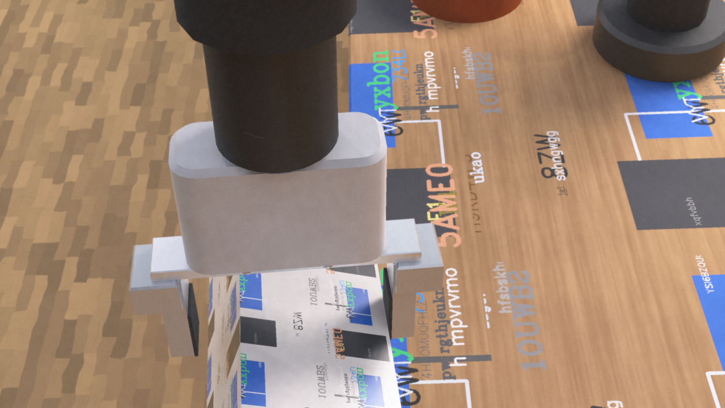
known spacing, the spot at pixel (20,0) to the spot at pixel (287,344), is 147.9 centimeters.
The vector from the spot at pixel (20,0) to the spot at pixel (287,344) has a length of 147.9 centimeters.
